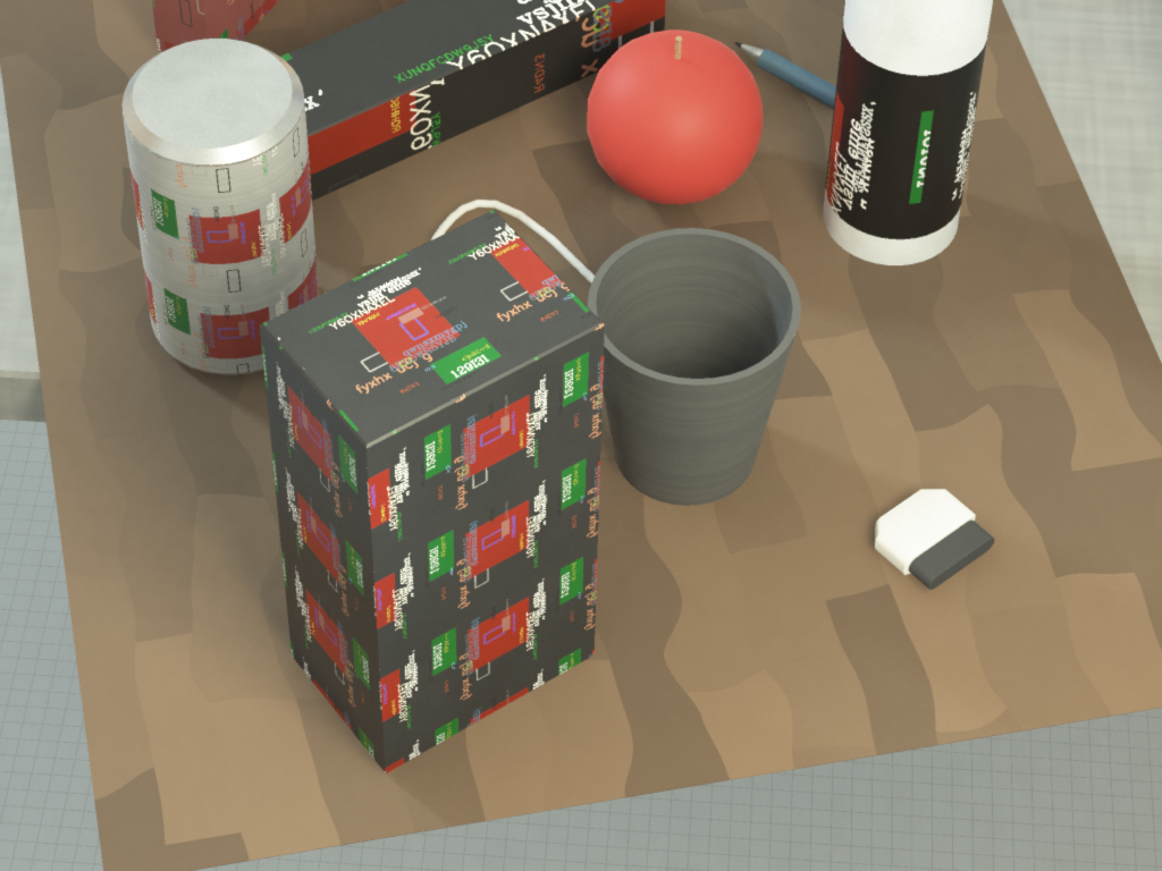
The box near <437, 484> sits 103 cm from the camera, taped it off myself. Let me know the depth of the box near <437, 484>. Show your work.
Depth ≈ 103.0 cm (your figure)
No estimate is needed, so the answer is 103.0 cm.
